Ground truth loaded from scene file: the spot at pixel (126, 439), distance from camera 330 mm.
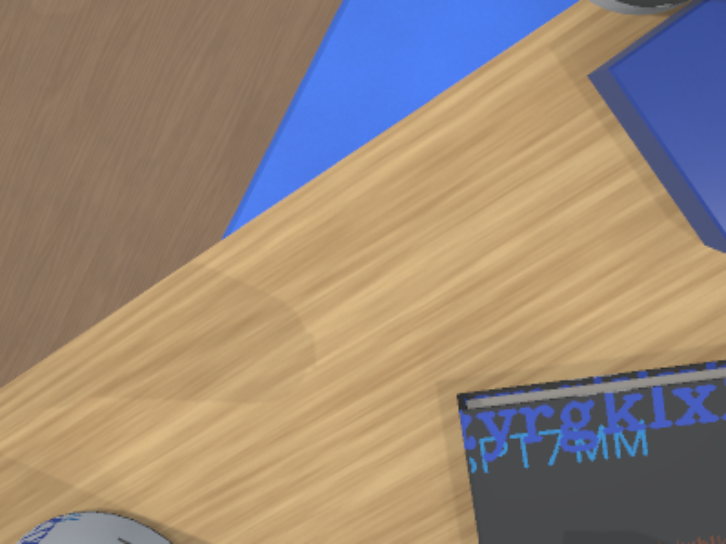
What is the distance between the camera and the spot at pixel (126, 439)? 330 mm
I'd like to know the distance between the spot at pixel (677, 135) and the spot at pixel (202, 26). 991 mm
